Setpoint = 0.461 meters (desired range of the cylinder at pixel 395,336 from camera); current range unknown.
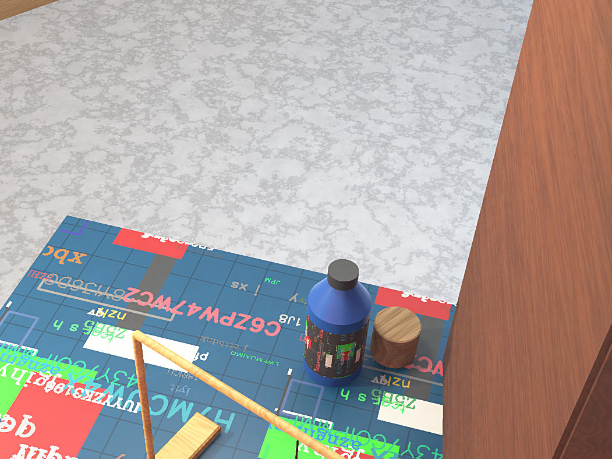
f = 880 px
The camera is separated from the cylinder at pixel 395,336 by 0.919 meters.
